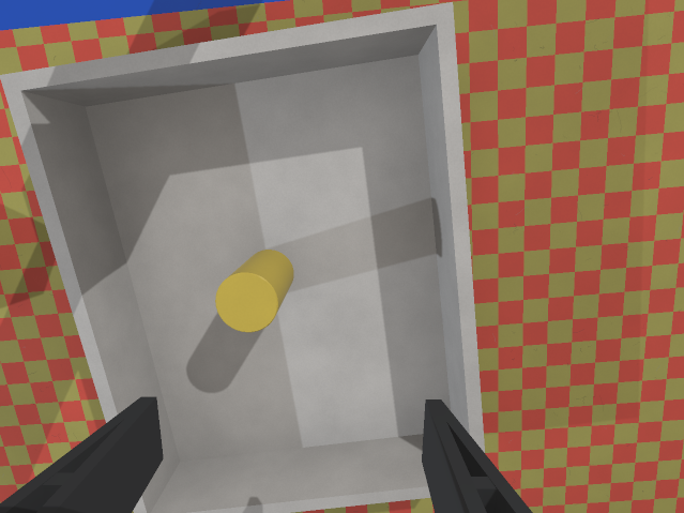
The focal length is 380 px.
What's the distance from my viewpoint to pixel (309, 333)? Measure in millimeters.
234
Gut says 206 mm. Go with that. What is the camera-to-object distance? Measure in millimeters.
234
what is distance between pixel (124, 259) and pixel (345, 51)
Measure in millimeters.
167
